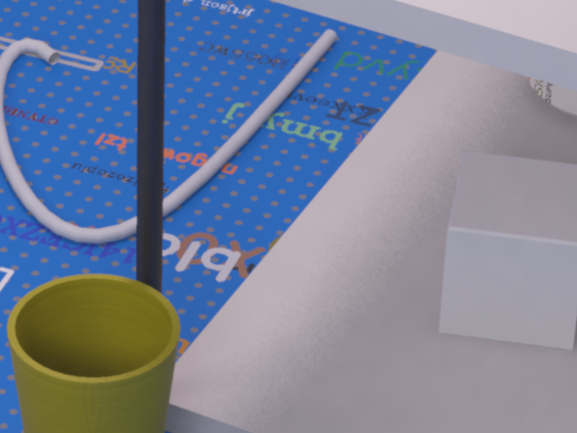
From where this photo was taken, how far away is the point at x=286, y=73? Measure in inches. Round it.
58
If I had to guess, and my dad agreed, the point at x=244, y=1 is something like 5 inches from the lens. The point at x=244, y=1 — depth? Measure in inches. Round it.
60
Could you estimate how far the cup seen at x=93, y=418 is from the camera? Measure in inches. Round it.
45
